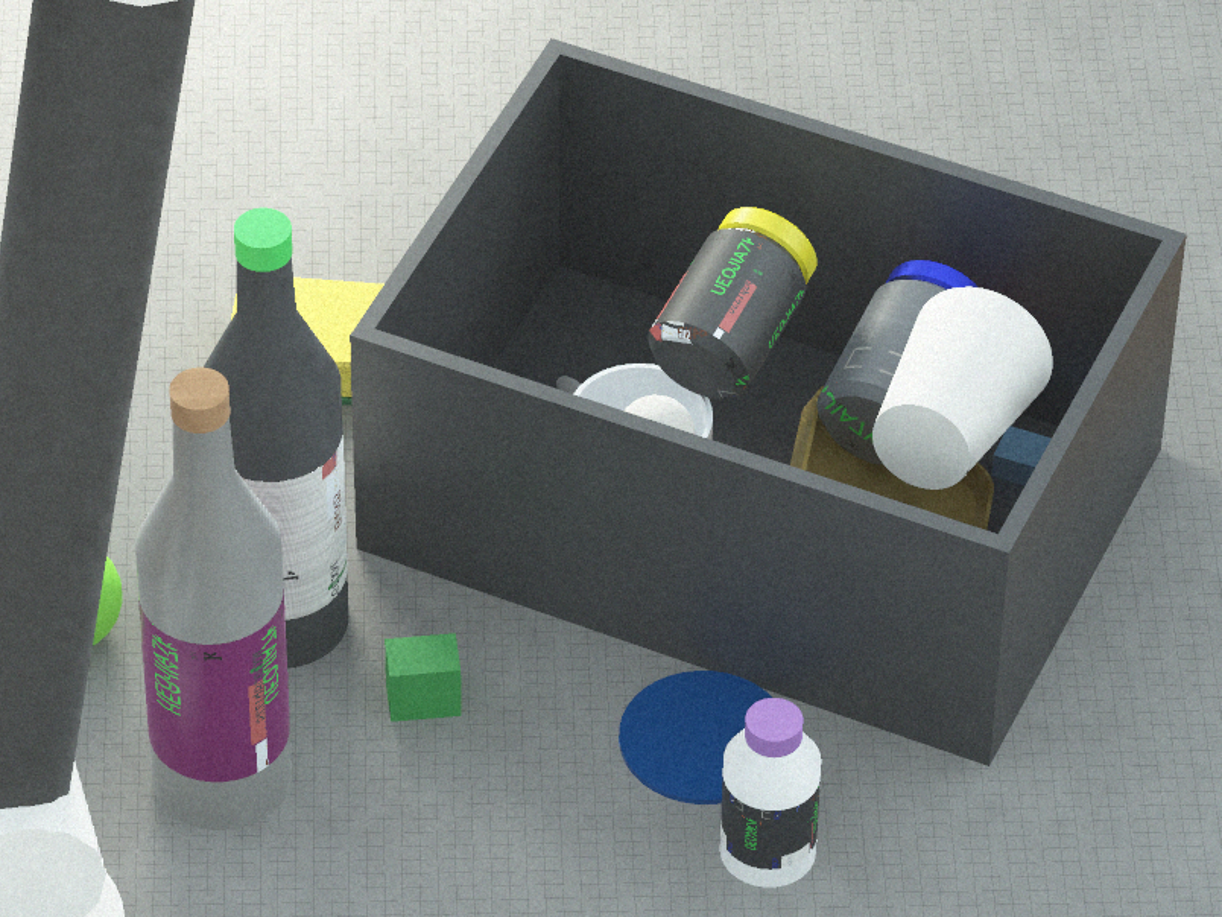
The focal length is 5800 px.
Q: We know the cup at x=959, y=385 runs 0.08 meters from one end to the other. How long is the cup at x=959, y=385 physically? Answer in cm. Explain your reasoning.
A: True span ≈ 8.0 cm (your figure)
No estimate is needed, so the answer is 8.0 cm.
